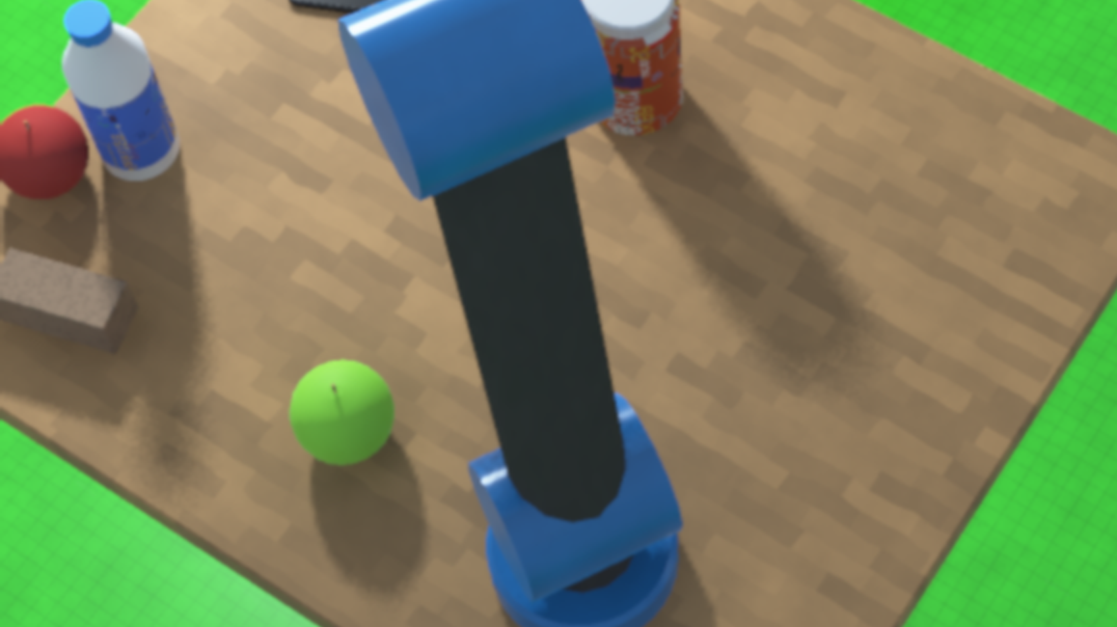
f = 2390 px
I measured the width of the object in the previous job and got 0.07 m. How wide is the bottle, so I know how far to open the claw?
~0.06 m.
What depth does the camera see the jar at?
~1.65 m.
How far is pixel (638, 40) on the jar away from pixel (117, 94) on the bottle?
~0.36 m.
